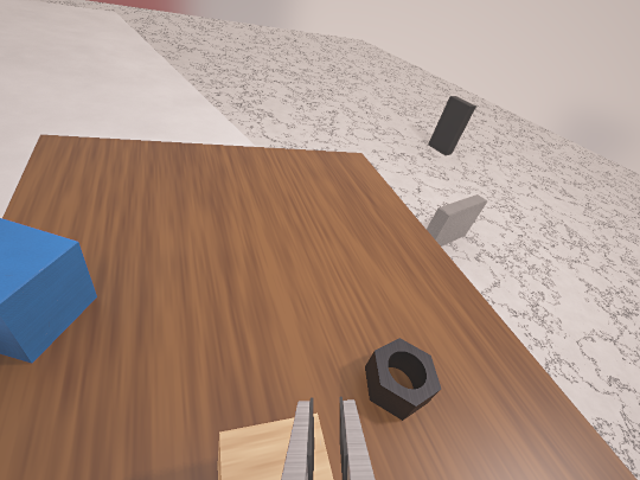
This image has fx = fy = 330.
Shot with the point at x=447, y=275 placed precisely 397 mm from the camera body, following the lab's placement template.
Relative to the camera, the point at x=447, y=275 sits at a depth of 397 mm.
